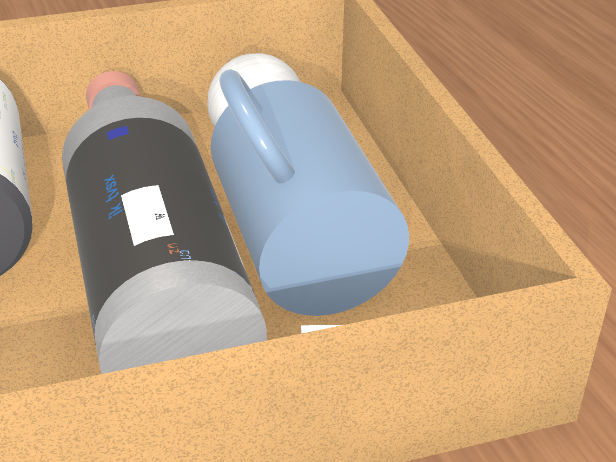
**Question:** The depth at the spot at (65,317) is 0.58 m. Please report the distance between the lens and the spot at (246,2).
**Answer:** The camera sees the spot at (246,2) at a depth of 0.725 m.

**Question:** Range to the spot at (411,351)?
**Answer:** The z-distance from the camera to the spot at (411,351) is 0.452 m.

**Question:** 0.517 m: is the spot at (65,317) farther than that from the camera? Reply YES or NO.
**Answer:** YES

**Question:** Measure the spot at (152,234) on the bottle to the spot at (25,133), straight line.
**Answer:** The distance from the spot at (152,234) on the bottle to the spot at (25,133) is 0.278 m.

